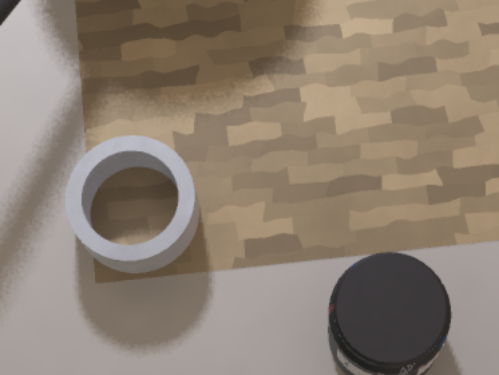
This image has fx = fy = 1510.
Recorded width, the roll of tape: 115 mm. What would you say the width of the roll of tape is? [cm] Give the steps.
Physical size = 11.5 cm (as stated)
There's nothing to calculate: the width is 11.5 cm.
